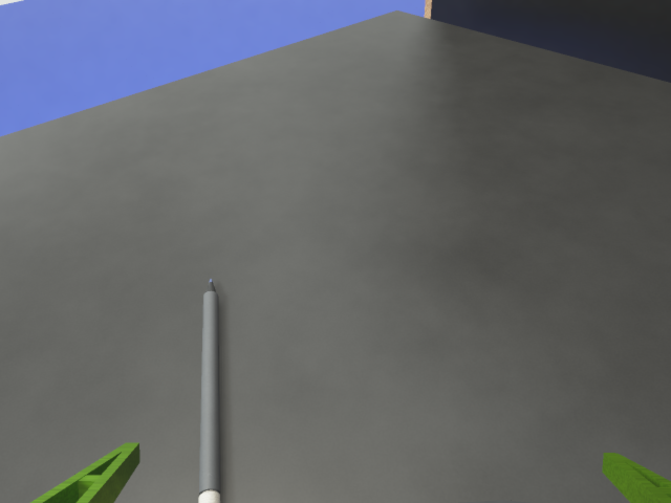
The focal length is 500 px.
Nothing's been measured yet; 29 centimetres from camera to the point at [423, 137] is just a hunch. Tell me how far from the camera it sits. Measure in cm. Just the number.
37.1

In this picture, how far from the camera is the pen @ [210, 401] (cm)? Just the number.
20

